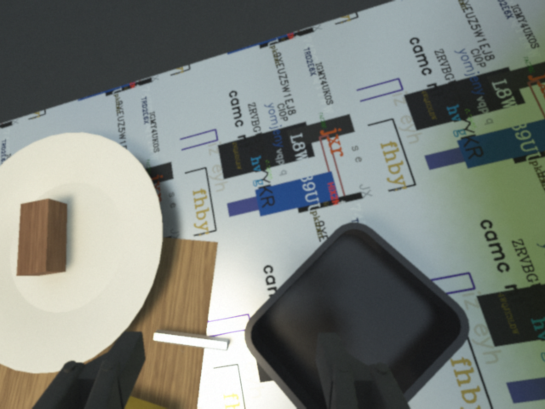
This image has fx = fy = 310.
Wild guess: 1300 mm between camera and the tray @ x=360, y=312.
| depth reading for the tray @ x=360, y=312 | 240 mm |
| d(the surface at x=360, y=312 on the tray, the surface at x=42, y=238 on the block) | 273 mm |
